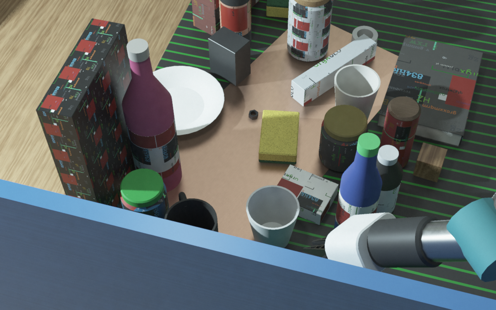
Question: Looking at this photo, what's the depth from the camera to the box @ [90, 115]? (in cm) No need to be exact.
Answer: 103 cm or so.

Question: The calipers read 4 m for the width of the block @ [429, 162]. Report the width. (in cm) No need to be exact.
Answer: 4 m can't be right. It looks like about 4 cm.

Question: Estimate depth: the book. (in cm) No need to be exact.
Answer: Maybe 134 cm.

